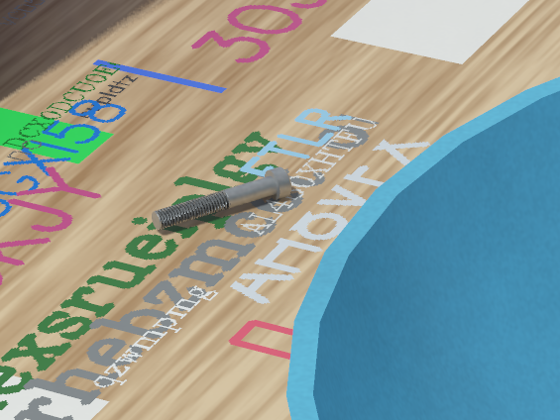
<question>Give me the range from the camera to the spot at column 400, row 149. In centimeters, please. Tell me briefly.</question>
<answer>56 centimetres or so.</answer>
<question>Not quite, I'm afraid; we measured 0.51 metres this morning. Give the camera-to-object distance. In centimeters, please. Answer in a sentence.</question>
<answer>It's 51 centimetres away.</answer>
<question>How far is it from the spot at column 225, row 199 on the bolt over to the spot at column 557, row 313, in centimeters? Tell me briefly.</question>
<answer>Straight line: 8.4 centimetres.</answer>
